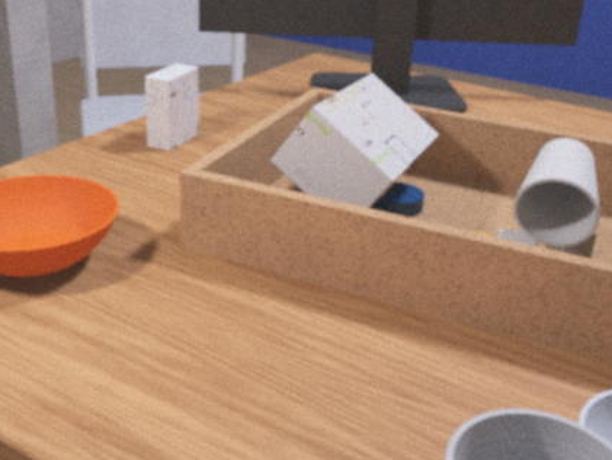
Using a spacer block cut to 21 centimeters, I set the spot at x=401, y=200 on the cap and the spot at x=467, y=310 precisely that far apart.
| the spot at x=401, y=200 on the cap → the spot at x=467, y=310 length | 21 centimeters |
